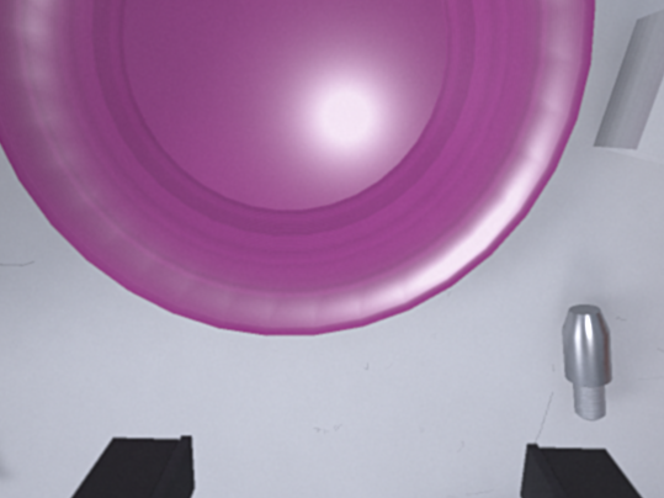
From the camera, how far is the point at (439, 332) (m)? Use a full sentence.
The point at (439, 332) sits 0.172 m from the camera.
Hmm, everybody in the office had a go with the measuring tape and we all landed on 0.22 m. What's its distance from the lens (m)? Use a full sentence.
The point at (439, 332) sits 0.22 m from the camera.
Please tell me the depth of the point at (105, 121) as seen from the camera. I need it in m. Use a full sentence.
The range from the camera to the point at (105, 121) is 0.196 m.
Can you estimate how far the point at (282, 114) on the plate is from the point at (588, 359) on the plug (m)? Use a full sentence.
The direct distance between the point at (588, 359) on the plug and the point at (282, 114) on the plate works out to 0.152 m.
